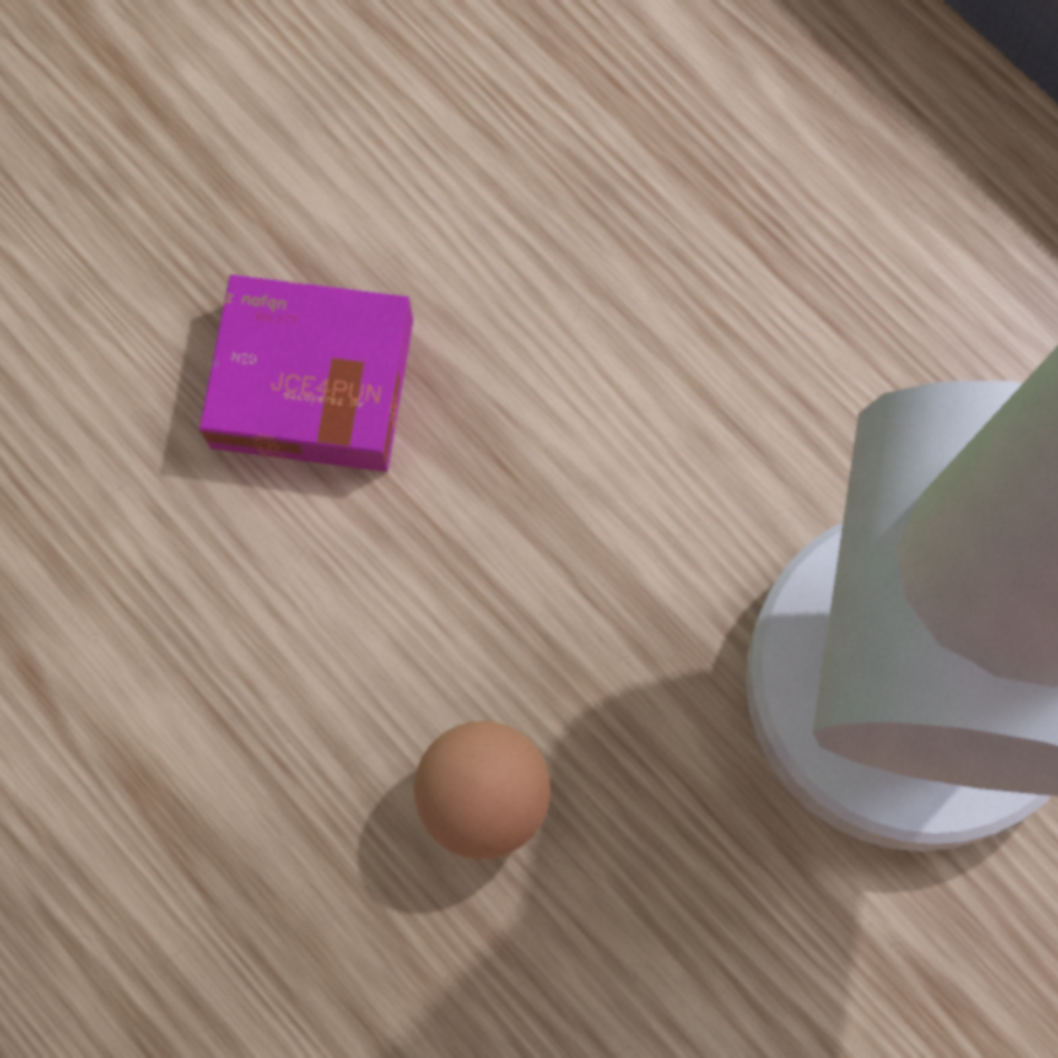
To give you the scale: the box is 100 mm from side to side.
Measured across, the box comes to 100 mm.
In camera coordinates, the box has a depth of 1015 mm.
